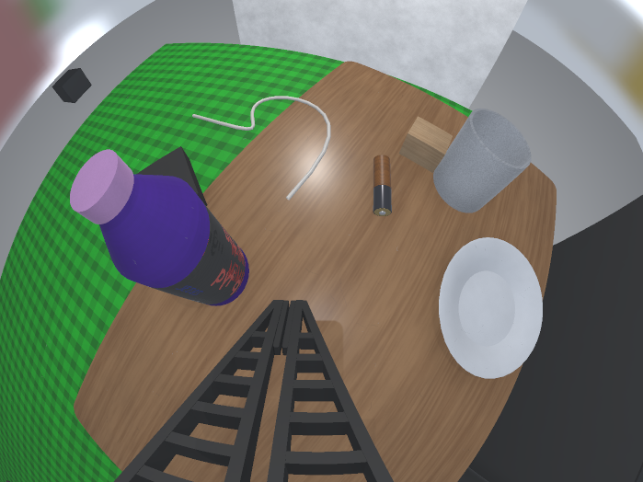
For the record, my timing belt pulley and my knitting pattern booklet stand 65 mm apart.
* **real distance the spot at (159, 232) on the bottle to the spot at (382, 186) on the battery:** 201 mm
